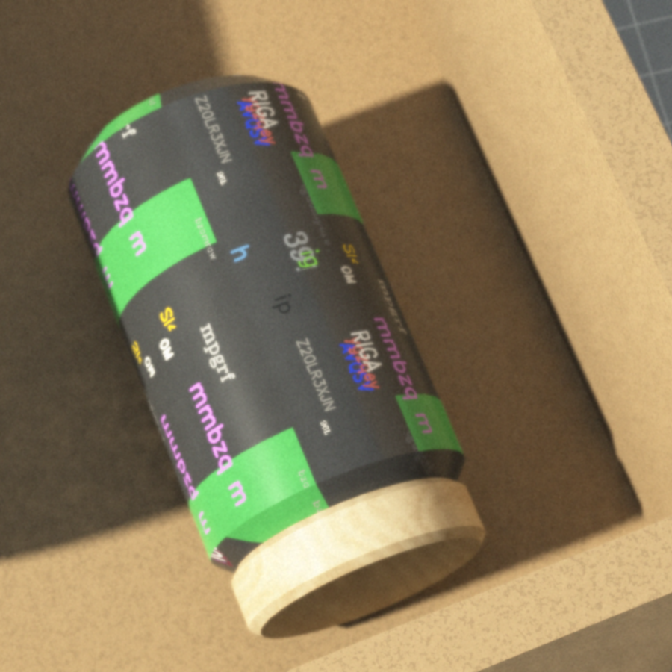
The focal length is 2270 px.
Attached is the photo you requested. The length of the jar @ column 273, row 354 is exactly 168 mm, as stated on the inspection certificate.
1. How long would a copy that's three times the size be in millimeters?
504
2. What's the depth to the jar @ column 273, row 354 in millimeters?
643
